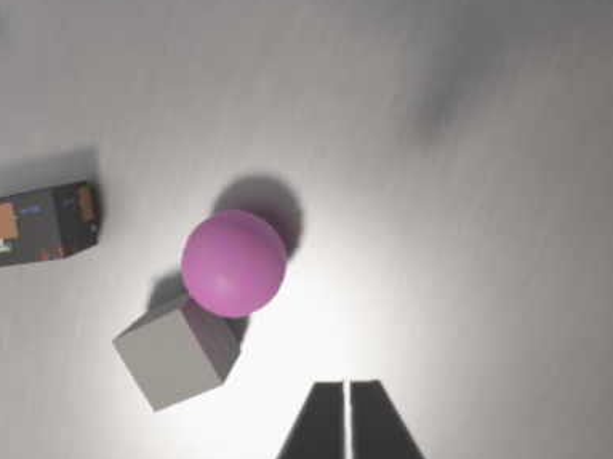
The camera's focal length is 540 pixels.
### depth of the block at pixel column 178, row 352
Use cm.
Roughly 21 cm

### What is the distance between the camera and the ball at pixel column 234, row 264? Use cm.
Roughly 19.5 cm

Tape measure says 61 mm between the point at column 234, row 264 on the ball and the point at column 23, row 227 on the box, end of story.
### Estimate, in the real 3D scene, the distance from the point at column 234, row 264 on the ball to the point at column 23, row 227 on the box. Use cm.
6.1 cm

